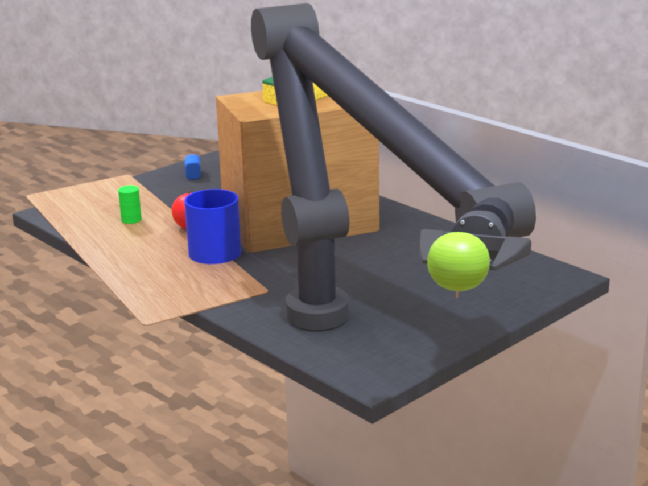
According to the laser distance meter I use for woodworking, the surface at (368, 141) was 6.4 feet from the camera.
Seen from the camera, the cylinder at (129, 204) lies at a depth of 6.8 feet.
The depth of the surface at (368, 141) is 6.4 feet.
